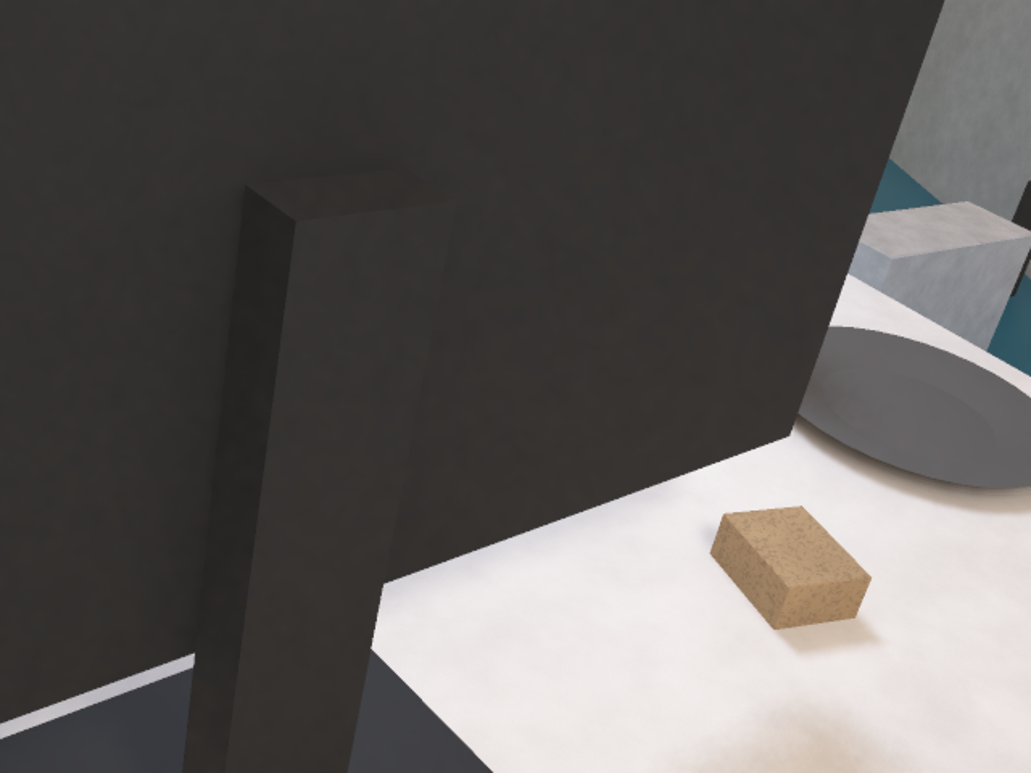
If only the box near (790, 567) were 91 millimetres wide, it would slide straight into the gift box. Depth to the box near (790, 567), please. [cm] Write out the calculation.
Actual span ≈ 8.2 cm
Edges: (732, 512), (839, 619)
Apparent span = √((839 - 732)² + (619 - 512)²) = 151 px
Focal length ≈ 1290 px
Depth = focal length · actual span / apparent span = 1290 · 8.2 / 151 = 70.1 cm
